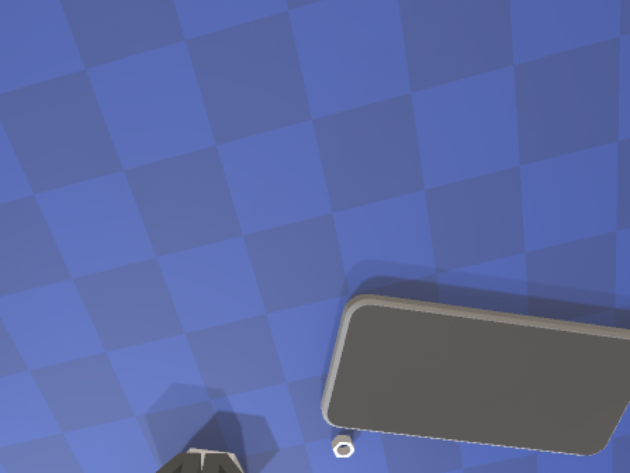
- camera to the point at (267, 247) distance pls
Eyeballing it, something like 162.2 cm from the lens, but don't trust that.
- 19.1 cm
